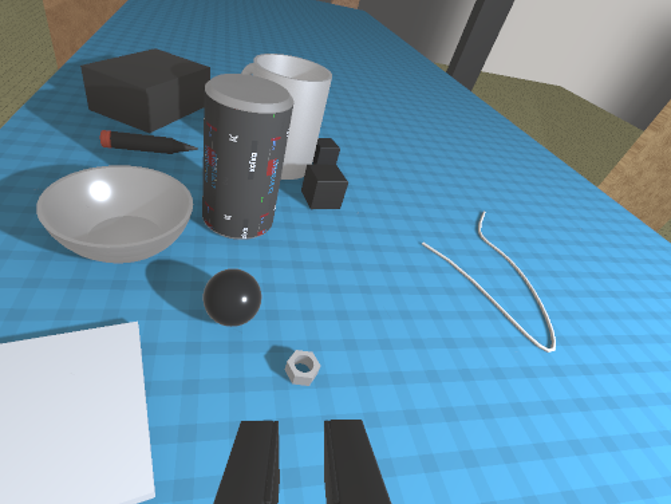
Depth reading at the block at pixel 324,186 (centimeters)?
approximately 37.7 cm
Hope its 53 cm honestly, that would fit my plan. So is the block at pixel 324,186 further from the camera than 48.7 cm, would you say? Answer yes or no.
no
